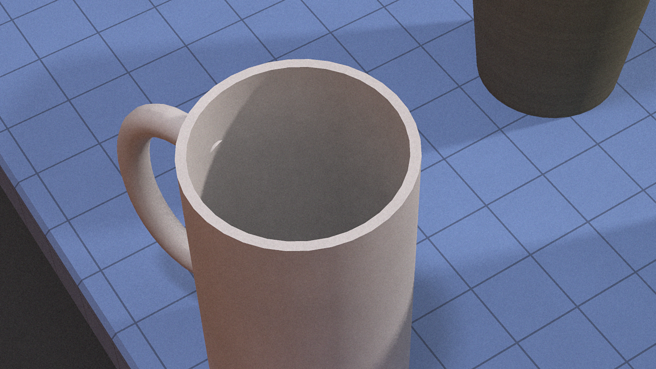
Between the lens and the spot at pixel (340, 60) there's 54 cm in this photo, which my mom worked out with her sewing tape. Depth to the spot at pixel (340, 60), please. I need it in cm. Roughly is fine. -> 54 cm.
